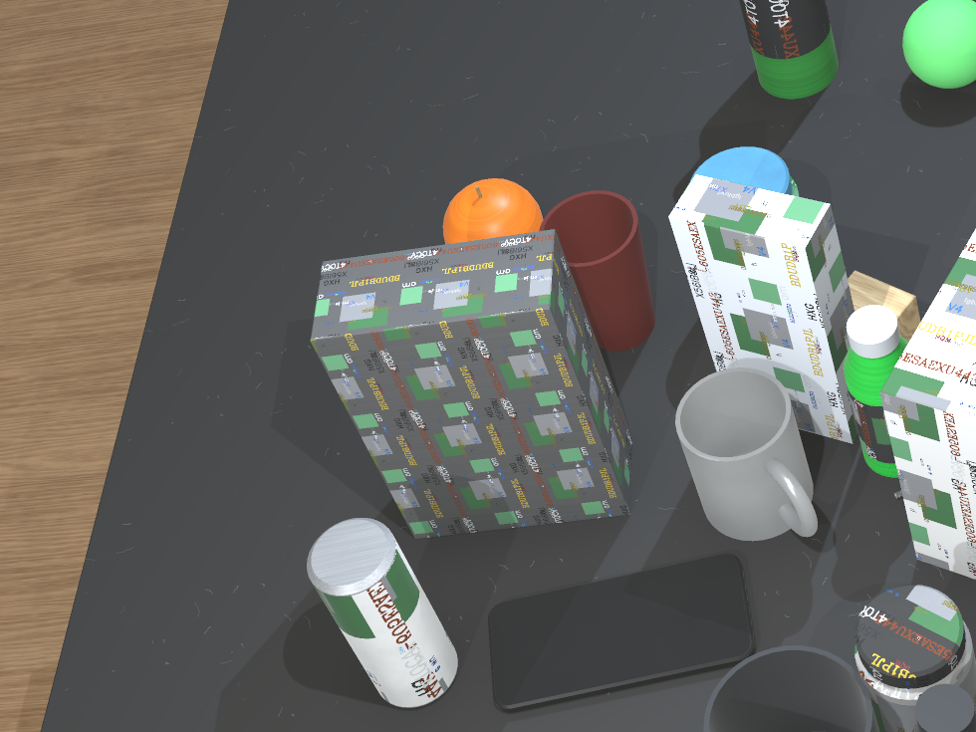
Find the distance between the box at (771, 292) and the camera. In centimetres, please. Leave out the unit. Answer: 126
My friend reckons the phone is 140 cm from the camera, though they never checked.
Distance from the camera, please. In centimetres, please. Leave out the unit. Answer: 129
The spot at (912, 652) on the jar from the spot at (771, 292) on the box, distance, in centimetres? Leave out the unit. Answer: 25
